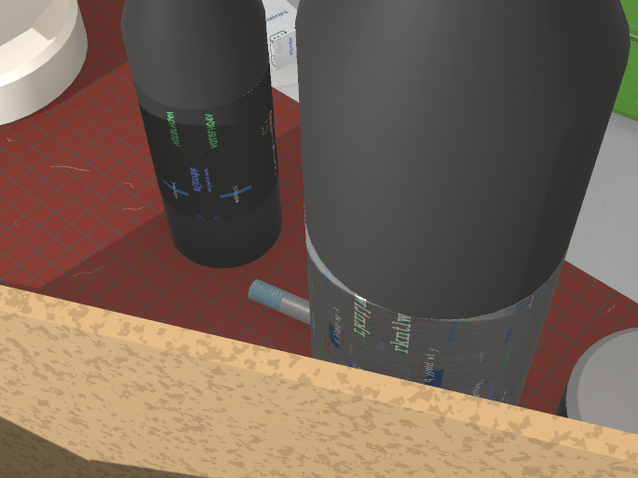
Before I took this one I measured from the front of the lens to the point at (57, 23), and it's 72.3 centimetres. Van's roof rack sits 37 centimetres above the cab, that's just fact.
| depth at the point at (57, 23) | 72.3 centimetres |
